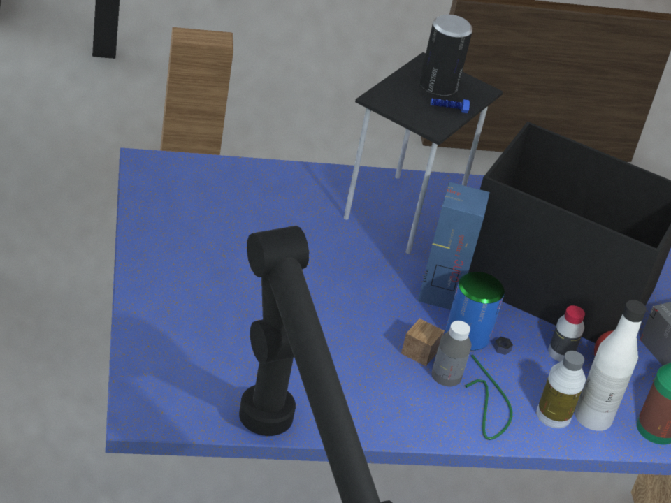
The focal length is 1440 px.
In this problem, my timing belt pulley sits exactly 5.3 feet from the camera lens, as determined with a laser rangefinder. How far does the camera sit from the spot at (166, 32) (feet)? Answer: Roughly 14.9 feet.
